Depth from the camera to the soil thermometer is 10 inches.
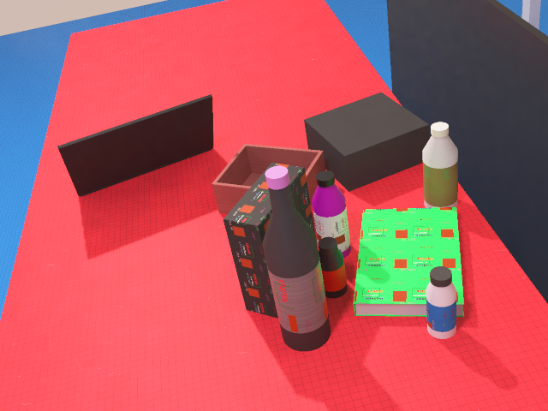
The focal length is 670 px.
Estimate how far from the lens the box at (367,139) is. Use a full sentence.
The depth of the box at (367,139) is 51.4 inches.
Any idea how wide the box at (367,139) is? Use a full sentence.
The true width of the box at (367,139) is 8.2 inches.
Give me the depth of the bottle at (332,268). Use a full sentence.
Measured from the camera, the bottle at (332,268) is 41.3 inches away.
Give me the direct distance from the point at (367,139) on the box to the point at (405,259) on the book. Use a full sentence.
The distance from the point at (367,139) on the box to the point at (405,259) on the book is 12 inches.
